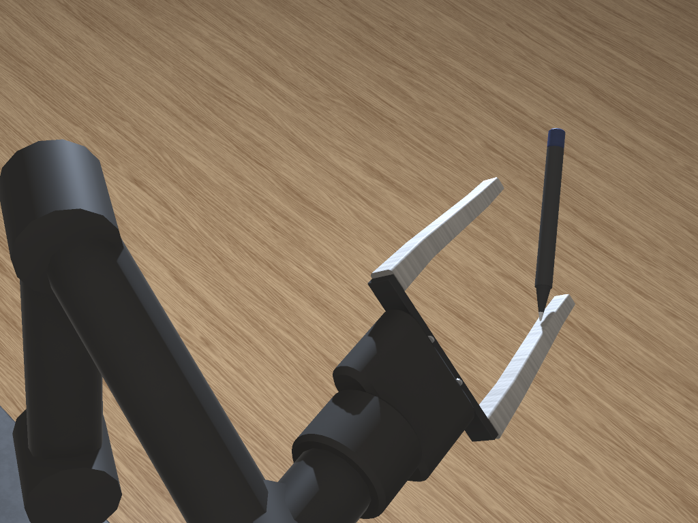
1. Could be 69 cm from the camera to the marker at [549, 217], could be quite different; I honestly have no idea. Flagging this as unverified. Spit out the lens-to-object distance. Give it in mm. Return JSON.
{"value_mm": 992}
